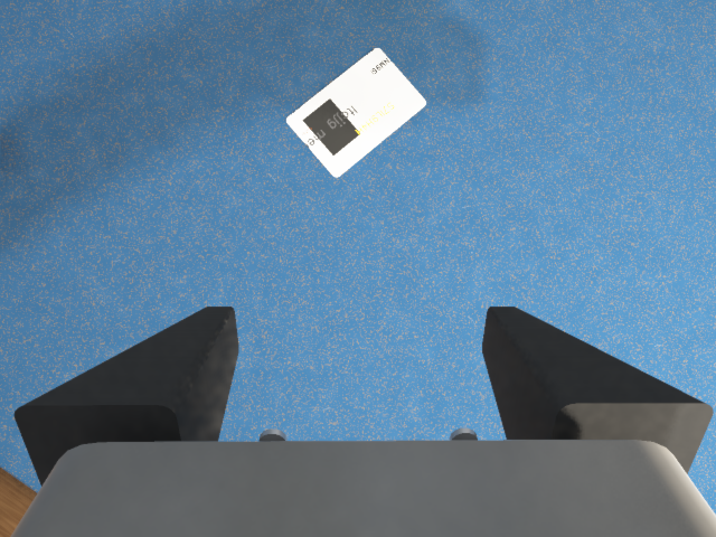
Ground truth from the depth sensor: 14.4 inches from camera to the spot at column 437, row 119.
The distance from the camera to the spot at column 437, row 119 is 14.4 inches.
